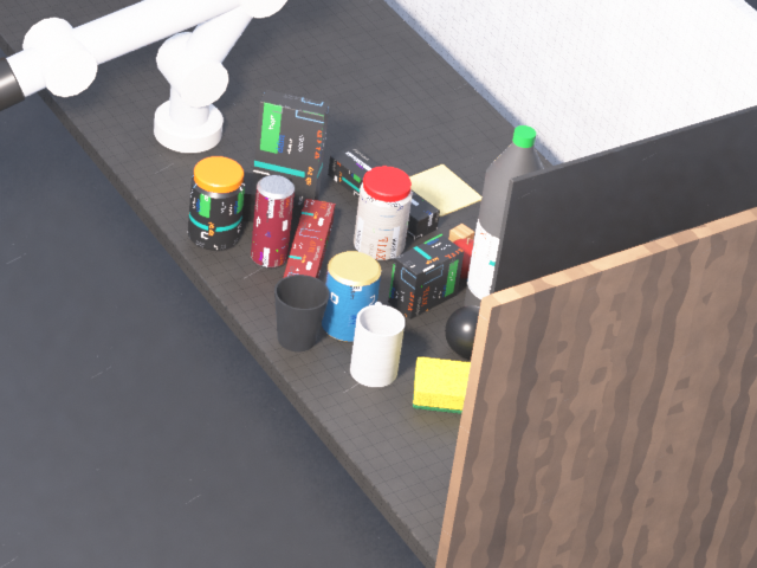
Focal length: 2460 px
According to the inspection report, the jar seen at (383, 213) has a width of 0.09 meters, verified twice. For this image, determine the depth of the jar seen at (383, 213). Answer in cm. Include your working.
Actual size = 9.0 cm (your figure)
Opposite edges: (357, 209), (409, 217)
Apparent size = √((409 − 357)² + (217 − 209)²) = 53 px
Depth = focal length × actual size ÷ apparent size = 2460 × 9.0 ÷ 53 = 417.7 cm
